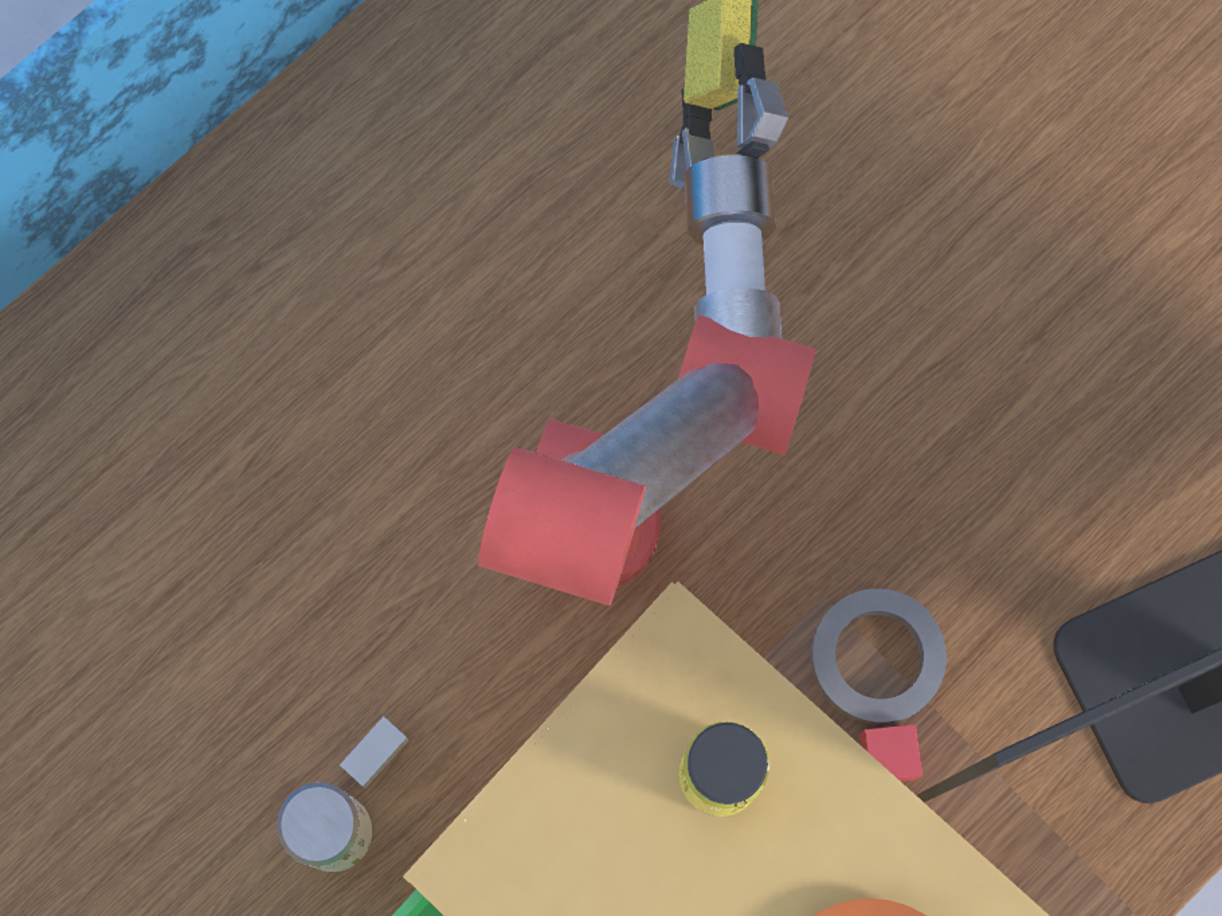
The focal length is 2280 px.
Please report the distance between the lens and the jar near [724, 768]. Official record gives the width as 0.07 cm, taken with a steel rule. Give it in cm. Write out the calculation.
0.07 cm can't be right, so I'll go by the picture.
True span ≈ 6.8 cm
Endpoints: (689, 801), (756, 735)
Apparent span = sqrt((756 - 689)^2 + (801 - 735)^2) = 94 px
Depth = focal length * true span / apparent span = 2280 * 6.8 / 94 = 164.9 cm
